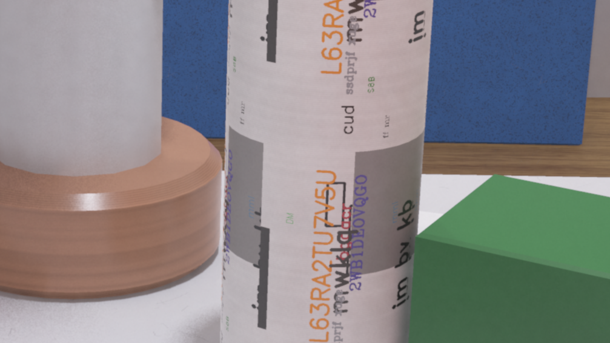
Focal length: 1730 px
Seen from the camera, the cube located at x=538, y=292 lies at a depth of 44.1 cm.
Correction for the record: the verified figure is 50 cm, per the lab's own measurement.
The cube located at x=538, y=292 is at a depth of 50 cm.
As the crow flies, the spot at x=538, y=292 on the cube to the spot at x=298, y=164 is 7.8 cm.
